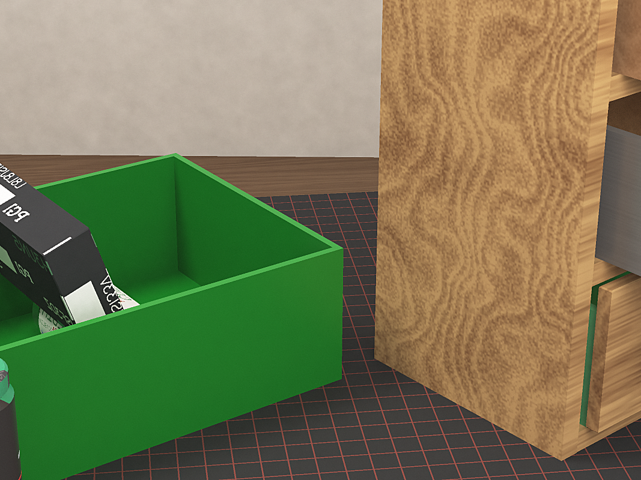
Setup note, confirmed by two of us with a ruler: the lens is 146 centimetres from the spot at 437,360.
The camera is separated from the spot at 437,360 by 146 centimetres.
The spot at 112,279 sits 167 centimetres from the camera.
